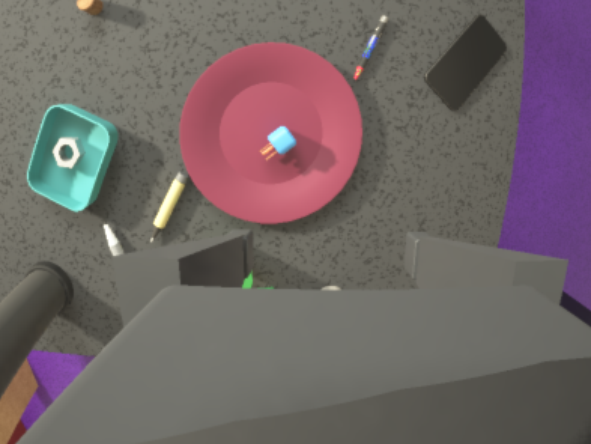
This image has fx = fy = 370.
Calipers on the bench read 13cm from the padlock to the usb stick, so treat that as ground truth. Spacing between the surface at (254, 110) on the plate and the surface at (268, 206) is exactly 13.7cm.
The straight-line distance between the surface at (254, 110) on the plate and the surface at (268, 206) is 13.7cm.
